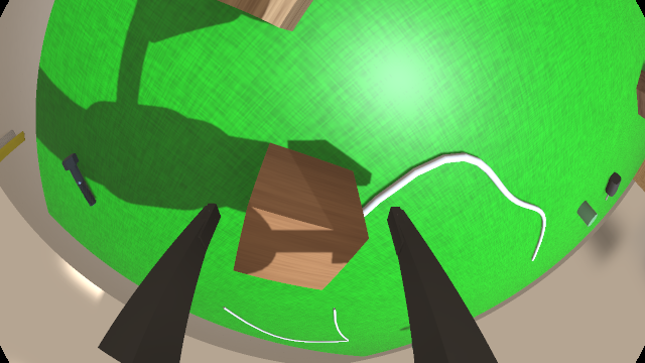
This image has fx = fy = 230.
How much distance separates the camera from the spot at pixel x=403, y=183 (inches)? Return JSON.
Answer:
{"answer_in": 5.4}
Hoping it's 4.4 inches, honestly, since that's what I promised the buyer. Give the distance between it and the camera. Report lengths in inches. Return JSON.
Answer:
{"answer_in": 5.4}
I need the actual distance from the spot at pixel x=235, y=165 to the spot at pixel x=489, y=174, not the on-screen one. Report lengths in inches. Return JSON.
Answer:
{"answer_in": 7.1}
